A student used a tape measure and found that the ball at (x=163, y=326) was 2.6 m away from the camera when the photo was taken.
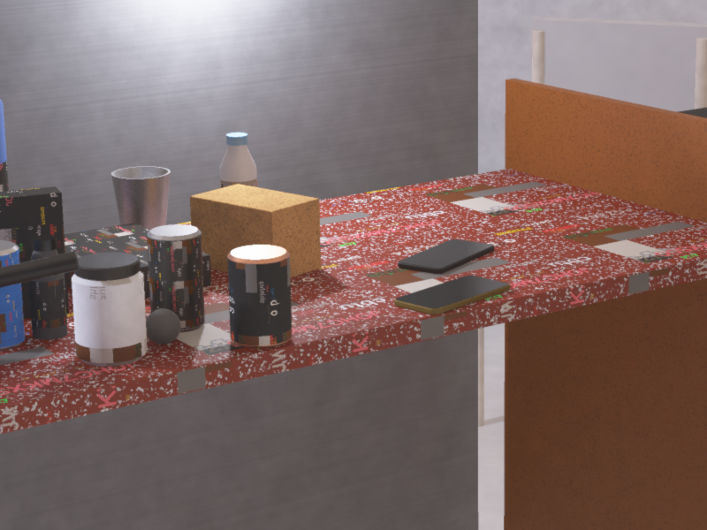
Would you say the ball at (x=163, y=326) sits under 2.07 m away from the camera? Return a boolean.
false

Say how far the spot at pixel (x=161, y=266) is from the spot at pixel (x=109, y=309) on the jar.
0.17 m

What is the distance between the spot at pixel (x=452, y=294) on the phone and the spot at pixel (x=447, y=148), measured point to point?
1 m

